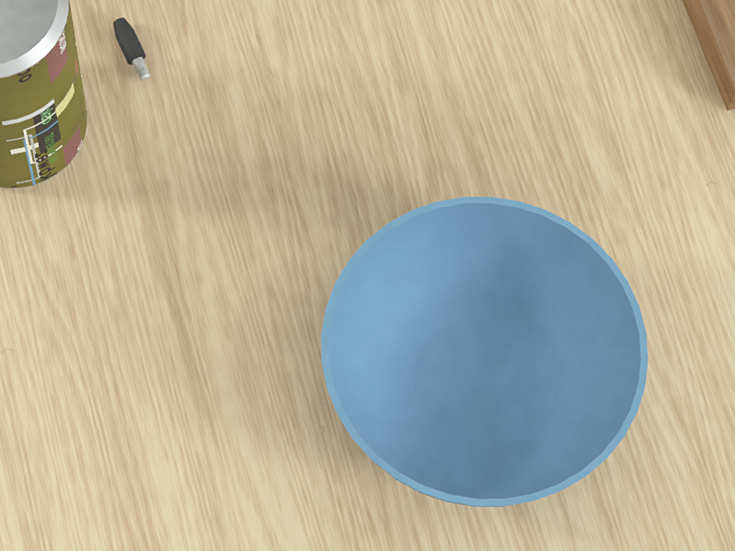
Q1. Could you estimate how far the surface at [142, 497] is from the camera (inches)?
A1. 39.5

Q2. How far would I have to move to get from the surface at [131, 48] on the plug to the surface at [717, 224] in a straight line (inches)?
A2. 10.8

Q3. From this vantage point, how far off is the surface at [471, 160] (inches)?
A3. 42

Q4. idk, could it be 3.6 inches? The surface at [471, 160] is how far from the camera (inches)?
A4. 42

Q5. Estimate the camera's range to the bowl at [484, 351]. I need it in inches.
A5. 40.5

